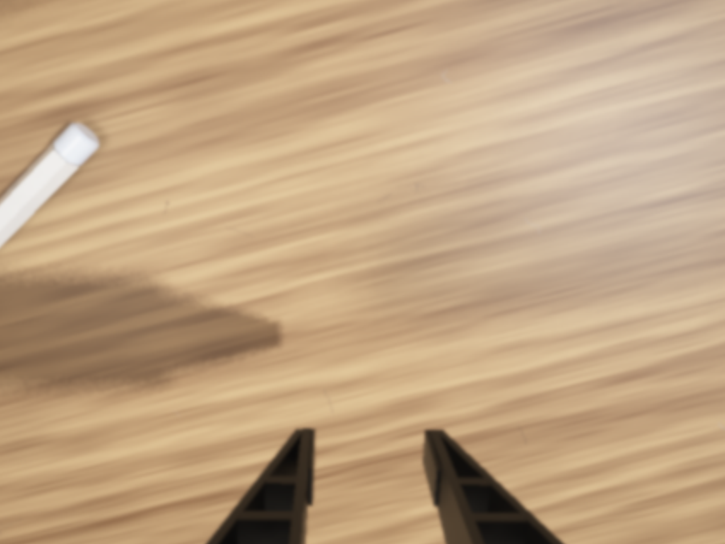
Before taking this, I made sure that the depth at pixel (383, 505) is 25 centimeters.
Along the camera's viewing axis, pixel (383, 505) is 25 centimeters out.
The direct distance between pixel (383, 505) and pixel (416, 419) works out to 4.5 centimeters.
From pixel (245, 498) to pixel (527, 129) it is 15.9 centimeters.
